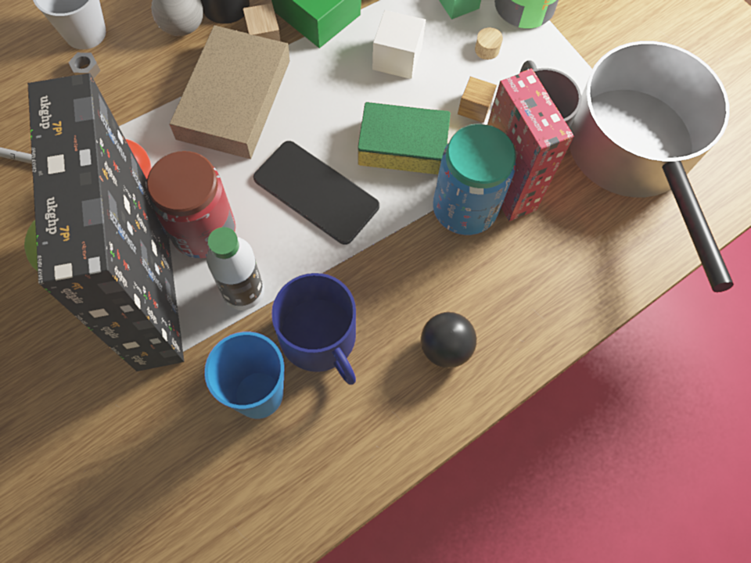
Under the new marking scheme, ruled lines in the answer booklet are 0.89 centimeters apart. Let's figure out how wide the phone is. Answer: 7.6 centimeters
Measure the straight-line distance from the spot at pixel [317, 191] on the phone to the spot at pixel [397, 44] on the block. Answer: 22.1 centimeters
